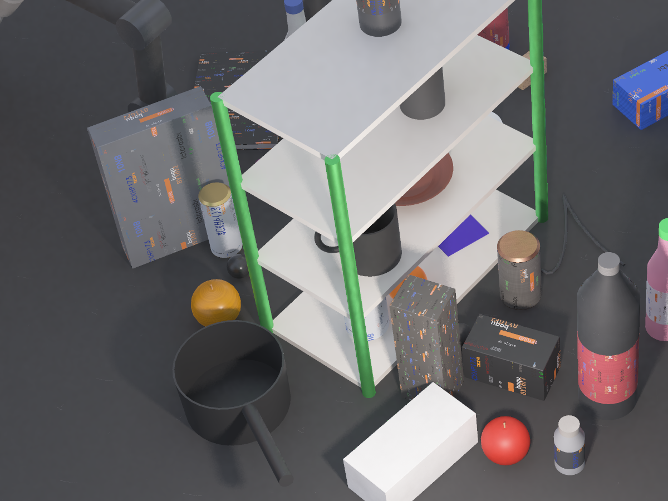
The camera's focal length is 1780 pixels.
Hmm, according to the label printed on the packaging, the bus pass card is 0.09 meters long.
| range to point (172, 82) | 3.24 meters. |
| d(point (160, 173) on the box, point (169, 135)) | 0.08 meters. |
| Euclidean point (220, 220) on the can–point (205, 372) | 0.26 meters. |
